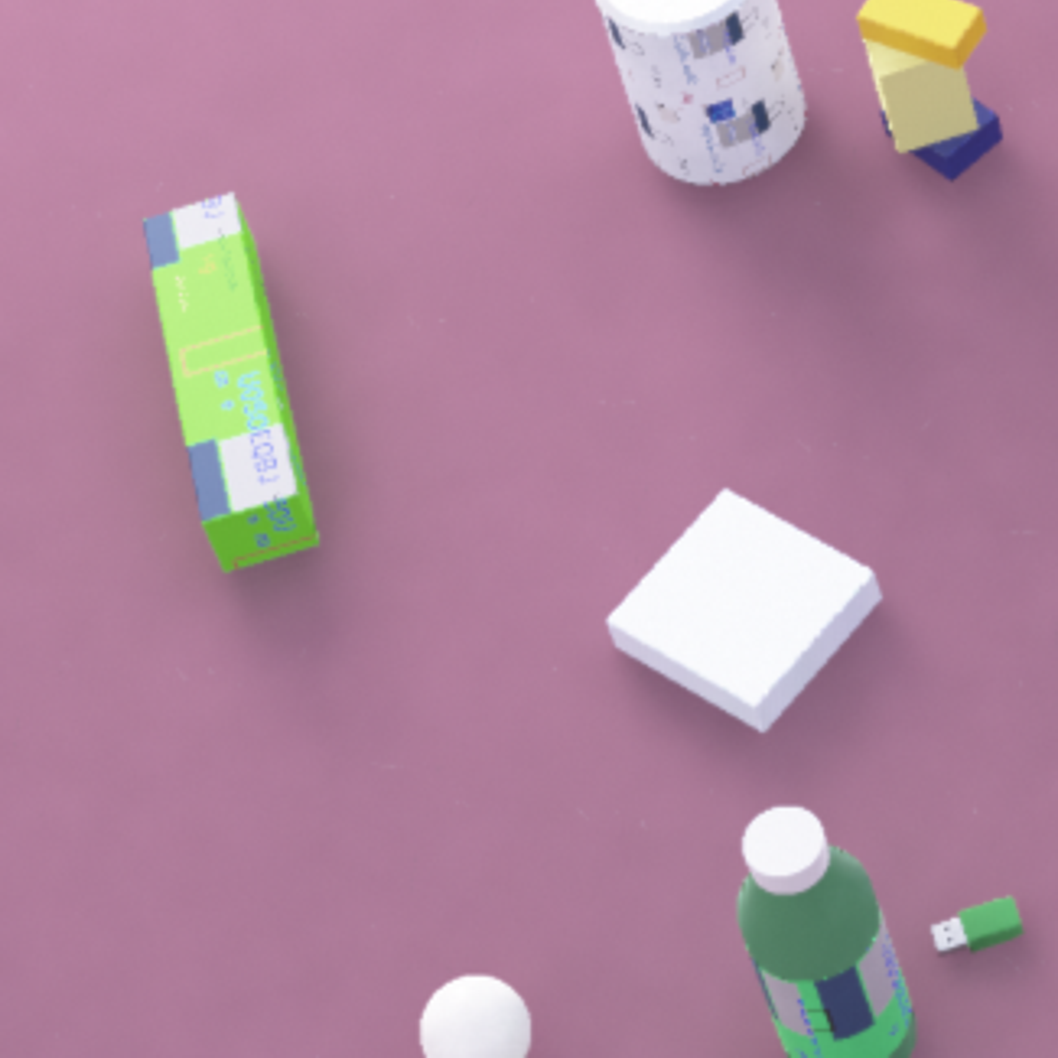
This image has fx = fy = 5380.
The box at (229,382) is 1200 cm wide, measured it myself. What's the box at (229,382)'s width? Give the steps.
1200 cm can't be right, so I'll go by the picture.
Depth ≈ 229.7 cm
Edge pixels: (178, 393), (280, 371)
Span in the image = √((280 - 178)² + (393 - 371)²) = 104 px
Physical span = depth × span in the image / focal length = 229.7 × 104 / 5380 = 4.4 cm
